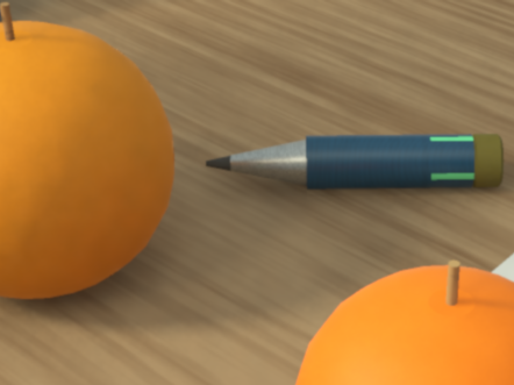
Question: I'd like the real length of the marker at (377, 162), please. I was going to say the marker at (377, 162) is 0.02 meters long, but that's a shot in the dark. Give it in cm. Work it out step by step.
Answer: Distance from the camera ~ 41.2 cm
Edge pixels: (206, 163), (502, 160)
Size in pixels = sqrt((502 - 206)**2 + (163 - 160)**2) = 296 px
Focal length ~ 1220 px
Real size = distance from the camera * size in pixels / focal length = 41.2 * 296 / 1220 = 10.0 cm
